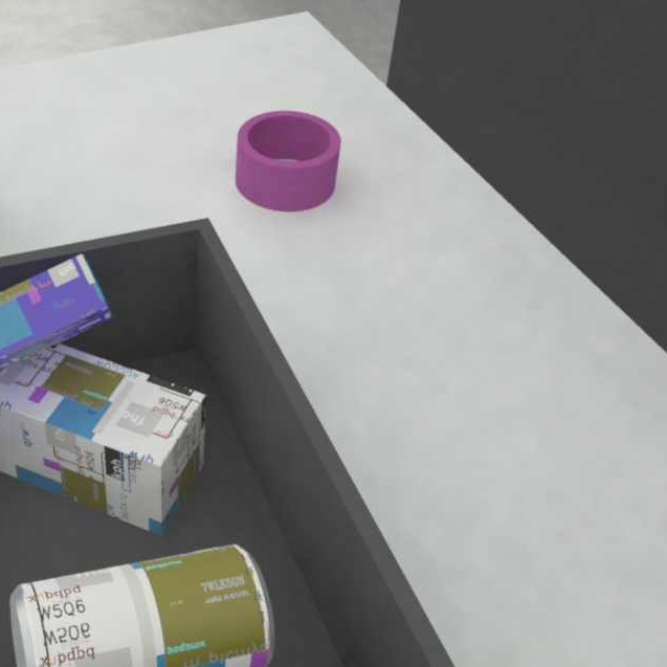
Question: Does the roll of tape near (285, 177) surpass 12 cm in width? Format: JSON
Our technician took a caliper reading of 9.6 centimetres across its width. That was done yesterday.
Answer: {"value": false}

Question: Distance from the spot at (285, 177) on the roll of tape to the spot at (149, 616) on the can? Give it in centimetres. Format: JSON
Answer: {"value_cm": 53.4}

